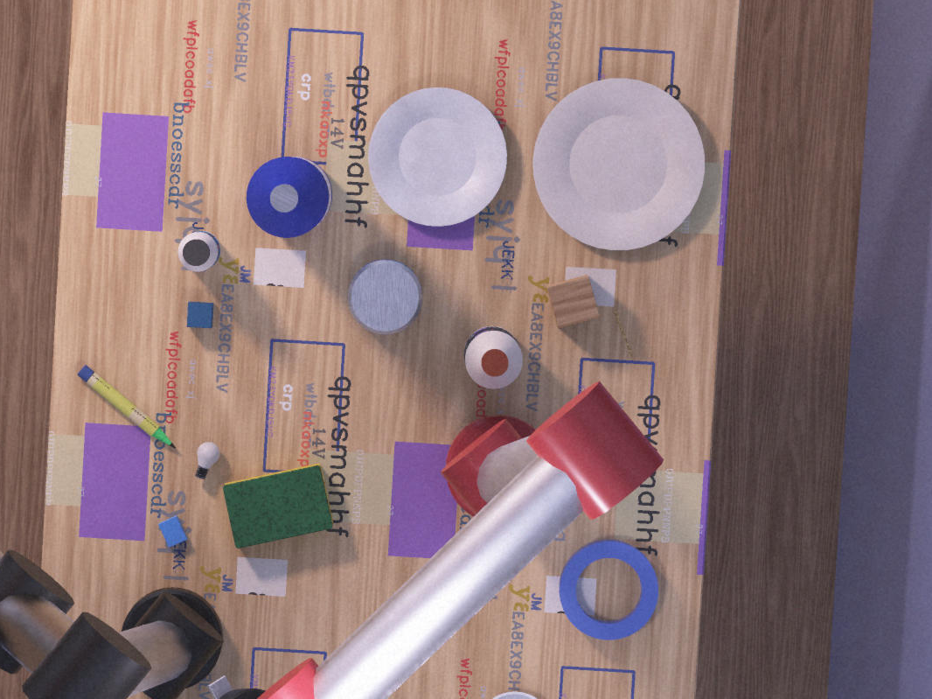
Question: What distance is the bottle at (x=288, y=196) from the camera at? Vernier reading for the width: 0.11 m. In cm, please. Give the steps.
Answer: Physical span ≈ 11.0 cm, as given
Edge pixels: (246, 197), (331, 197)
Apparent span = 331 - 246 = 85 px
Focal length ≈ 3780 px
Depth = focal length × physical span / apparent span = 3780 × 11.0 / 85 = 489.2 cm
